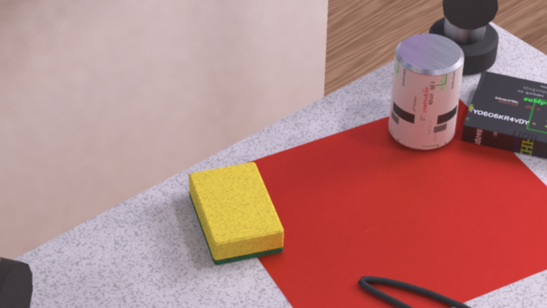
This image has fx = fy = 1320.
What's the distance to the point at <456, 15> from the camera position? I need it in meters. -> Maybe 1.51 metres.
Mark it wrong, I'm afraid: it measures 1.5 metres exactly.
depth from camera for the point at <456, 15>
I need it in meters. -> It's 1.5 metres.
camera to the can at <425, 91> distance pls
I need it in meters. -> The camera is 1.39 metres from the can at <425, 91>.
